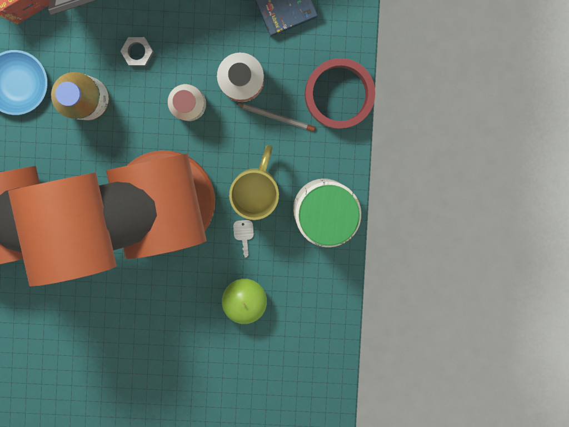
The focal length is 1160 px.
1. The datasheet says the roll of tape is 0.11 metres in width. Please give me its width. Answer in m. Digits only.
0.11
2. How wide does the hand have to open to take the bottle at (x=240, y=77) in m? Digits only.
0.07
